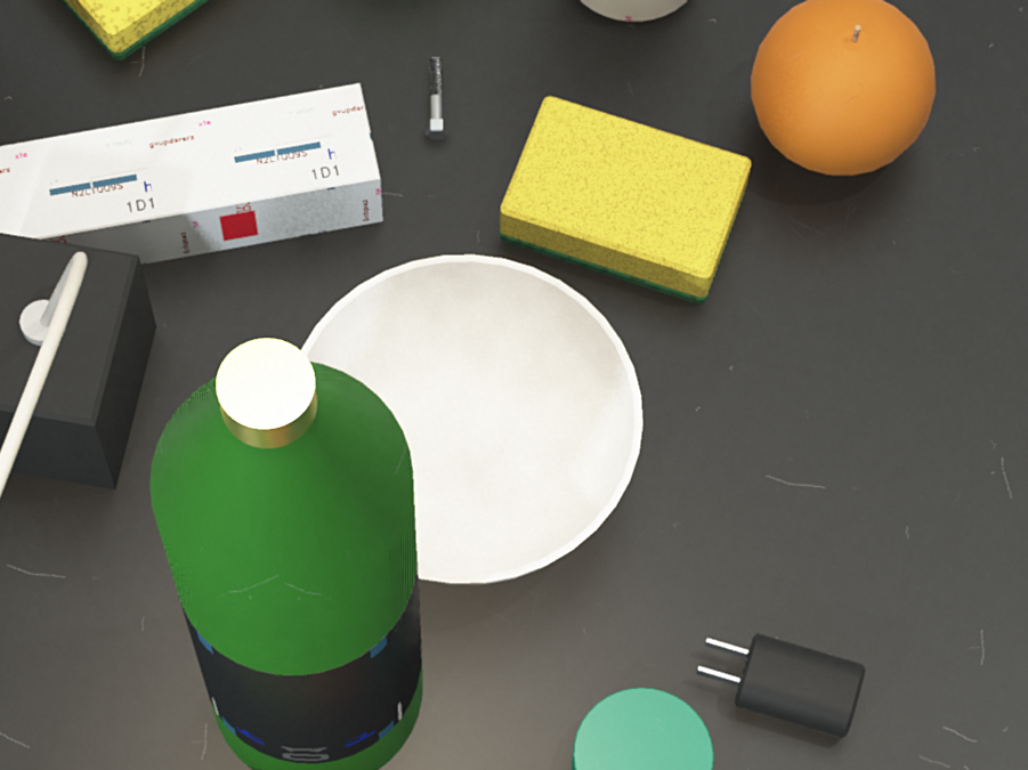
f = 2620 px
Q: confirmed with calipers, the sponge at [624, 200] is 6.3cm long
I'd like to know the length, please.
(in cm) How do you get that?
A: Real size = 6.3 cm (given)
So the length is 6.3 cm.
